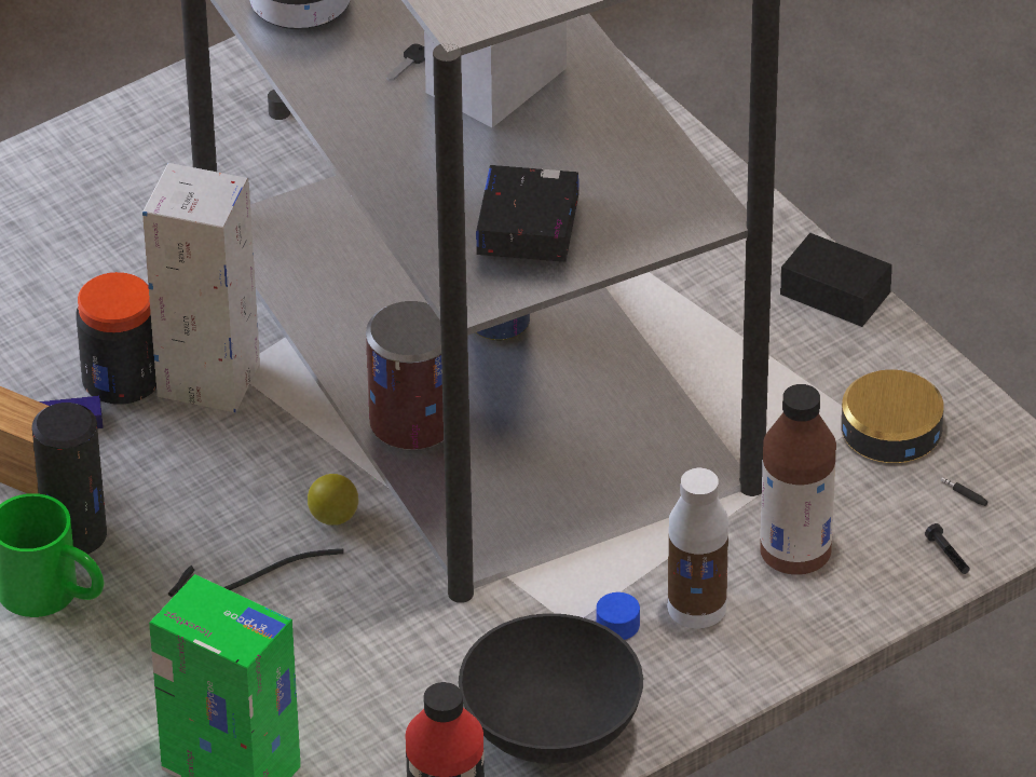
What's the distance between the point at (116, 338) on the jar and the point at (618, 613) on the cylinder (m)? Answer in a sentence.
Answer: The straight-line distance between the point at (116, 338) on the jar and the point at (618, 613) on the cylinder is 0.5 m.
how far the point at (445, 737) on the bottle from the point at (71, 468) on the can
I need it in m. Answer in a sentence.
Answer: The segment joining the point at (445, 737) on the bottle and the point at (71, 468) on the can has a length of 0.44 m.
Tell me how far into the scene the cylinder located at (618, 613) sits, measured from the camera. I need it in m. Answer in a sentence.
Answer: The z-distance from the camera to the cylinder located at (618, 613) is 4.21 m.
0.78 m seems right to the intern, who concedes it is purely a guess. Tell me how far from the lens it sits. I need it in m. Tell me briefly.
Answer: The cylinder located at (618, 613) sits 4.21 m from the camera.
